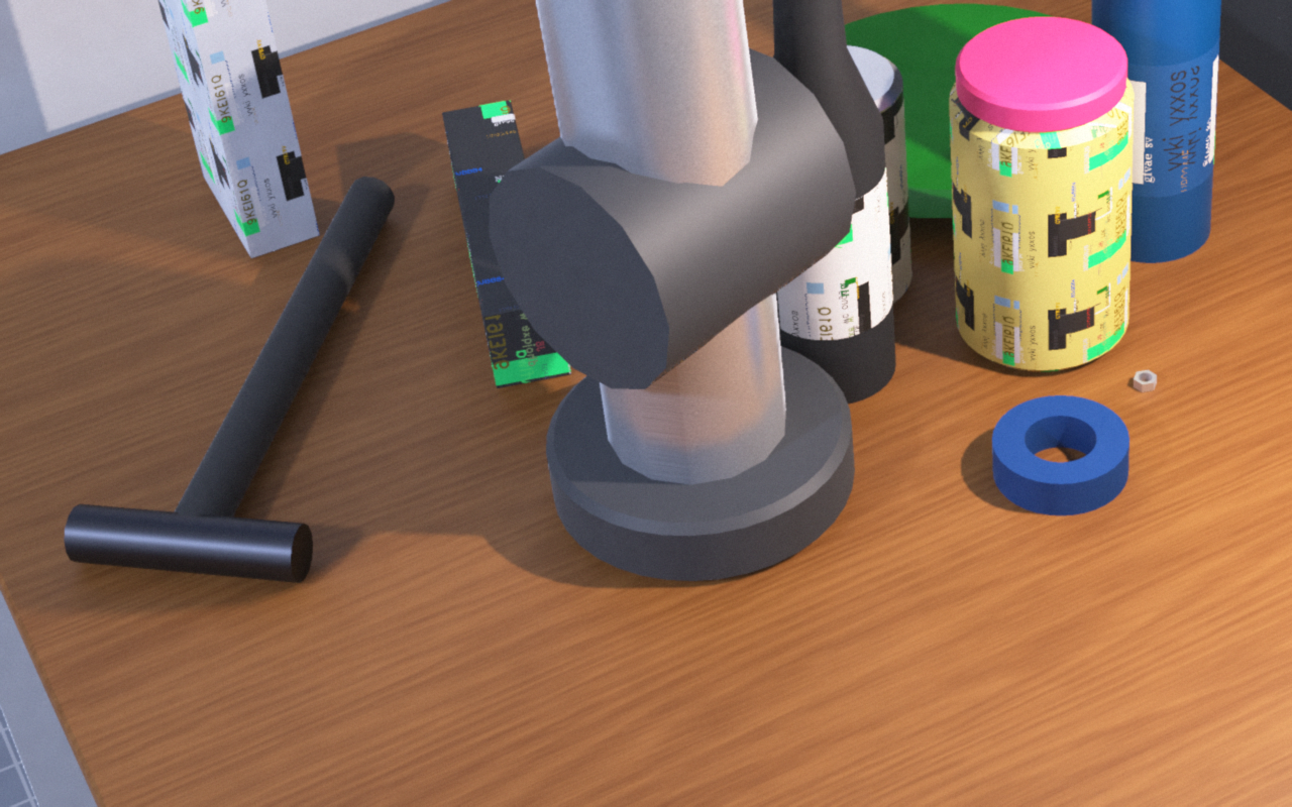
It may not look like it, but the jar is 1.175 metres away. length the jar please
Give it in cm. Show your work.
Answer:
Distance = 117.5 cm (from the question)
Edges: (1041, 17), (1041, 371)
Apparent span = 371 - 17 = 354 px
Focal length ≈ 2540 px
True span = distance * apparent span / focal length = 117.5 * 354 / 2540 = 16.4 cm
